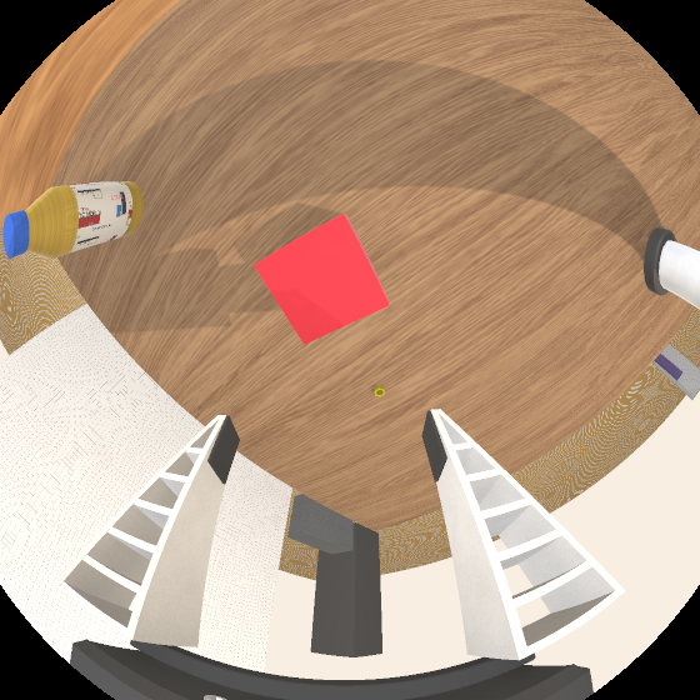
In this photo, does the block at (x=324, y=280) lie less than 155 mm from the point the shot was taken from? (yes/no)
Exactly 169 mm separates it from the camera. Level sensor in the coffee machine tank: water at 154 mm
No
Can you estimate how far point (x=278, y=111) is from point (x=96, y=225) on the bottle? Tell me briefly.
193 mm
